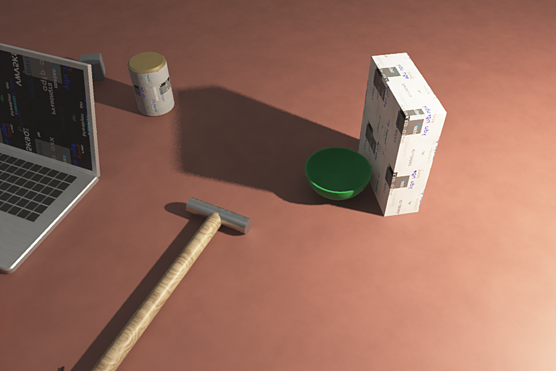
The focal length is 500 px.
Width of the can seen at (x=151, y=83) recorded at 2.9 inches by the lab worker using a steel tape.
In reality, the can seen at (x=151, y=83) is 2.9 inches wide.
